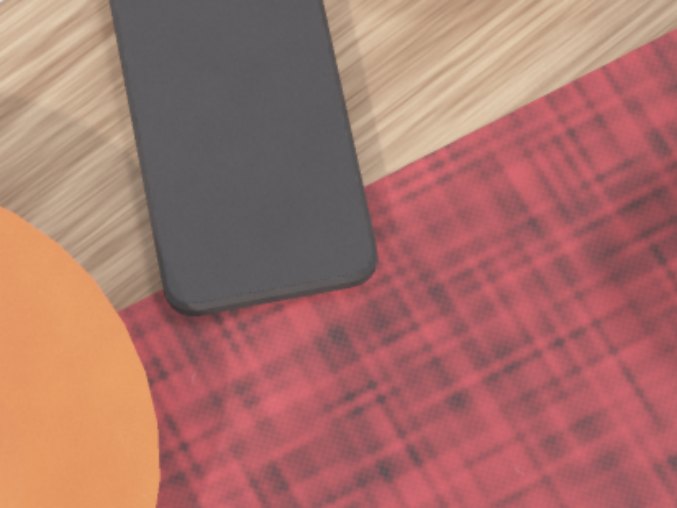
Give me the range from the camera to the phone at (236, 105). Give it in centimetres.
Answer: roughly 96.4 cm
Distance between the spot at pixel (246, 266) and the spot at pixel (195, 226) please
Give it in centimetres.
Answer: roughly 2.1 cm
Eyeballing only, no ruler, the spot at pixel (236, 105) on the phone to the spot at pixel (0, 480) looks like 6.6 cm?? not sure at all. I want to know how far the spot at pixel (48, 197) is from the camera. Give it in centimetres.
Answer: roughly 96.2 cm
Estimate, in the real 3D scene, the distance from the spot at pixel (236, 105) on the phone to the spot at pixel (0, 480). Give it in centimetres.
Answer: roughly 14.6 cm
